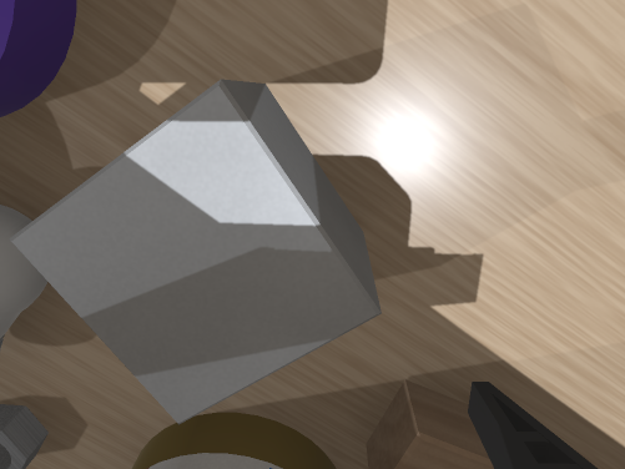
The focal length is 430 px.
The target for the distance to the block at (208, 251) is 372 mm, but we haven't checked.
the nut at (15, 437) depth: 121 mm
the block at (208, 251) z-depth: 64 mm
